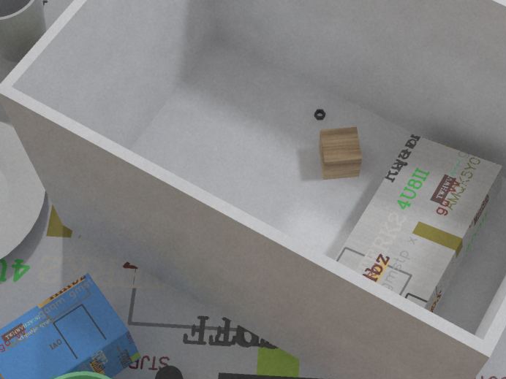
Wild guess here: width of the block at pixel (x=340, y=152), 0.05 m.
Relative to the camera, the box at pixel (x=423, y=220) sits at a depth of 0.77 m.
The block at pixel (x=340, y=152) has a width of 0.04 m.
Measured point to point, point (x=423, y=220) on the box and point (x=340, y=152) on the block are 0.1 m apart.
